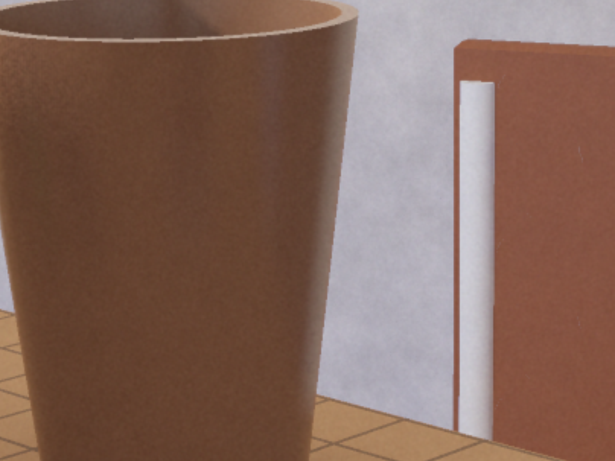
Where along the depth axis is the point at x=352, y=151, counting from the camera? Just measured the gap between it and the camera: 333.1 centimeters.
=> 333.1 centimeters
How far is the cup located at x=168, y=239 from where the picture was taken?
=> Approximately 48 centimeters
